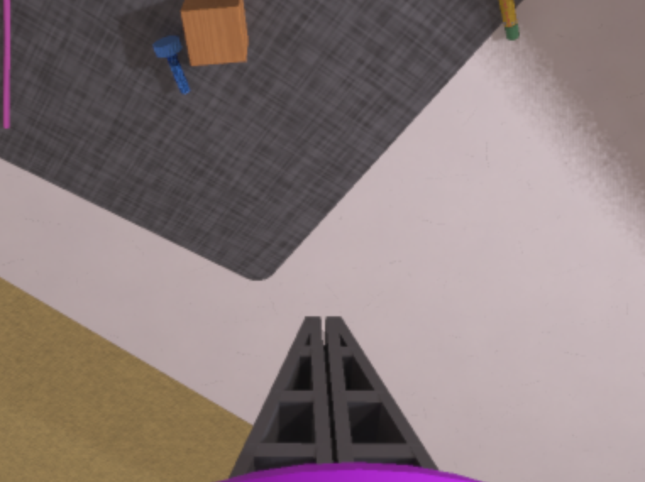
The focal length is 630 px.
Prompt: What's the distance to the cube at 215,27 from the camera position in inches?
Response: 15.8 inches.

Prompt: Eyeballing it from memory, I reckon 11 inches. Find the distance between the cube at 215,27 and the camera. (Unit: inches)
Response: Its depth is about 15.8 inches.

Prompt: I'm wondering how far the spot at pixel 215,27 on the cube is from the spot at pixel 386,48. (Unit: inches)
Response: Around 5.1 inches, point to point.

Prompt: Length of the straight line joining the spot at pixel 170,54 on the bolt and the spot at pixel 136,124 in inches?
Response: Somewhere around 3 inches.

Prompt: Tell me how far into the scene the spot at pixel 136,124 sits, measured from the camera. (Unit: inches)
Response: Its depth is about 19 inches.

